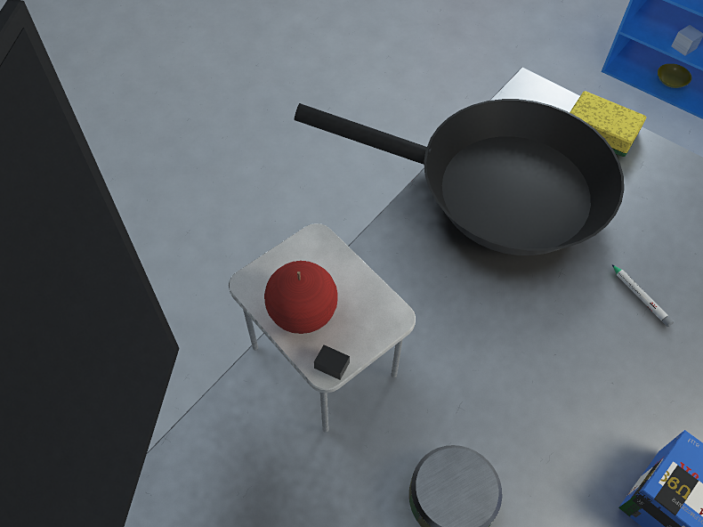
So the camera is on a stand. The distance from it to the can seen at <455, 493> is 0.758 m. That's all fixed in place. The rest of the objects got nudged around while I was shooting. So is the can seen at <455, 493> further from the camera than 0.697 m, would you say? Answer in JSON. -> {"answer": true}
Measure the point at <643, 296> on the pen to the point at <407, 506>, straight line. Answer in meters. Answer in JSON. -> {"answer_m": 0.432}
